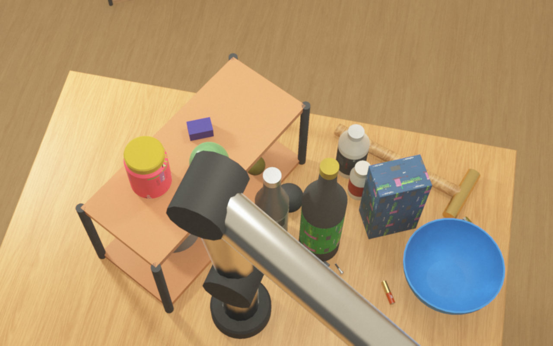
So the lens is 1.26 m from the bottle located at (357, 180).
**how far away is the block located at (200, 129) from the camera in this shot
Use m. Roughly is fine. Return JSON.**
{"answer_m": 1.15}

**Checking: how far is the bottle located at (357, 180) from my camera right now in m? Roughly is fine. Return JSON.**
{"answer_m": 1.26}

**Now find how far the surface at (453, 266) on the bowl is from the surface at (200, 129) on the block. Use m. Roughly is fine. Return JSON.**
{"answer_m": 0.44}

